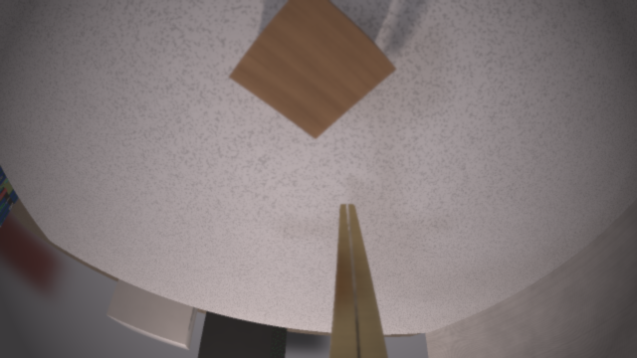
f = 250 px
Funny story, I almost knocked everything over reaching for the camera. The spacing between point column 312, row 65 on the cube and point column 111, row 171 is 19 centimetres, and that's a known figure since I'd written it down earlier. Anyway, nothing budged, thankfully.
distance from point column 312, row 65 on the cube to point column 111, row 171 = 19 centimetres.
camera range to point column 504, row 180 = 15 centimetres.
